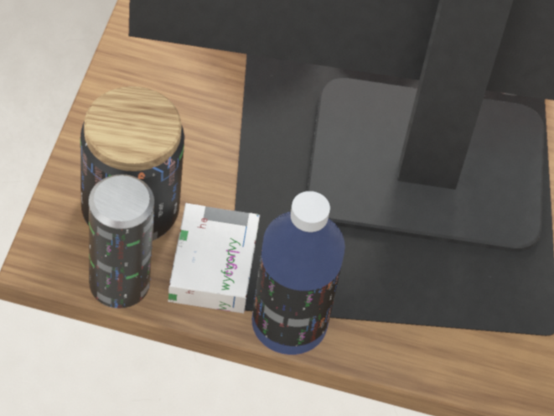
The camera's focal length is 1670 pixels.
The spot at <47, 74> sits 8.4 ft from the camera.
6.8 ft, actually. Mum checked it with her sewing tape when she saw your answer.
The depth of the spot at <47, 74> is 6.8 ft.
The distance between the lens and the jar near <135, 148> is 3.7 ft.
